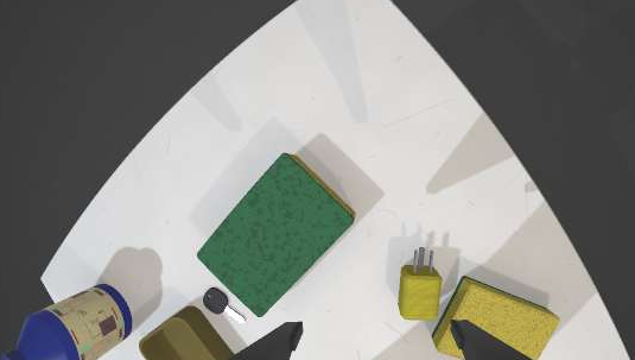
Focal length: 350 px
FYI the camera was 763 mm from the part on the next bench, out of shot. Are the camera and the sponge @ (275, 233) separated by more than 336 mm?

no

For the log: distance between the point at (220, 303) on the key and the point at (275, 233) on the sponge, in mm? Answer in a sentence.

The segment joining the point at (220, 303) on the key and the point at (275, 233) on the sponge has a length of 106 mm.

